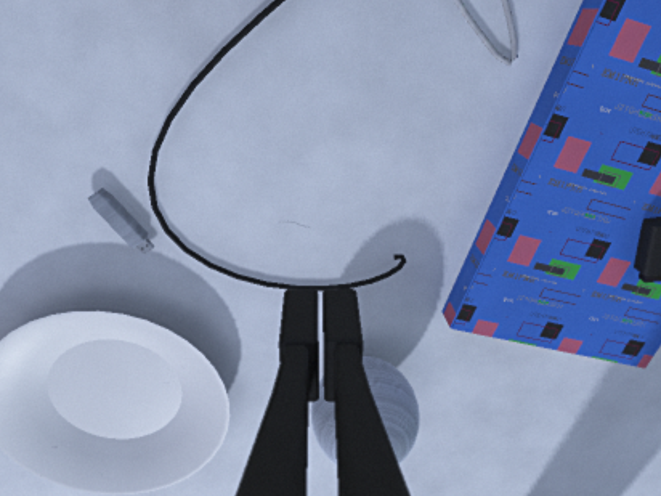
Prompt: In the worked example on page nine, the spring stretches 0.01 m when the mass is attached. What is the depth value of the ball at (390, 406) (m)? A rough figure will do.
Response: 0.28 m

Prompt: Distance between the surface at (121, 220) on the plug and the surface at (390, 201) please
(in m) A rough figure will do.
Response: 0.15 m

